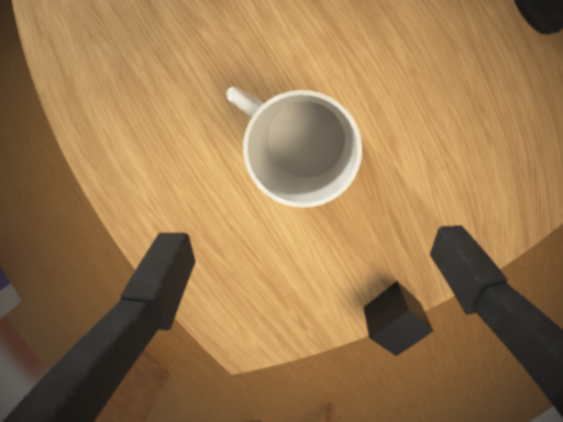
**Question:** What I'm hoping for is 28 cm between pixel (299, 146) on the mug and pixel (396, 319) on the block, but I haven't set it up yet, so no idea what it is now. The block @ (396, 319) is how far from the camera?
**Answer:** 25.4 cm

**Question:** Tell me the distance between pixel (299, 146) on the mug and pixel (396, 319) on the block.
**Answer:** 20.9 cm

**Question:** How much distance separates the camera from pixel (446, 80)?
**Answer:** 21.6 cm

